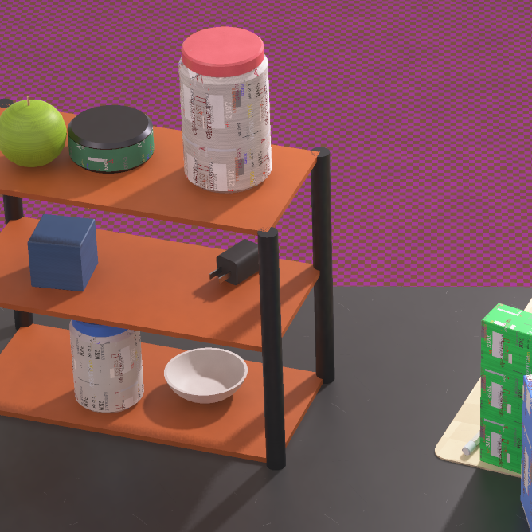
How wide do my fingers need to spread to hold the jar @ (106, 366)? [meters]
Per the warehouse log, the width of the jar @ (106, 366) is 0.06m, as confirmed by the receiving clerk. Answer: 0.06m
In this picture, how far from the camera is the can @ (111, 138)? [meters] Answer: approximately 2.42m
